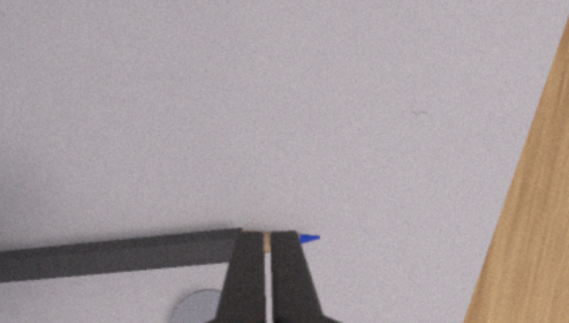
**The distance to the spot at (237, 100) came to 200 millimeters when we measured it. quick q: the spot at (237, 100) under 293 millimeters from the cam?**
yes

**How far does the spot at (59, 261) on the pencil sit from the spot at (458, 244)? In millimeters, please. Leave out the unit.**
130

